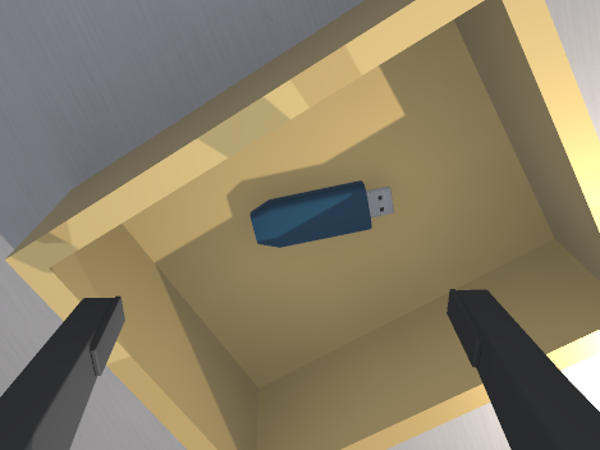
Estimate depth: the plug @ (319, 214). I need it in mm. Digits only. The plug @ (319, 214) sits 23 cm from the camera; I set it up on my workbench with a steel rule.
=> 230
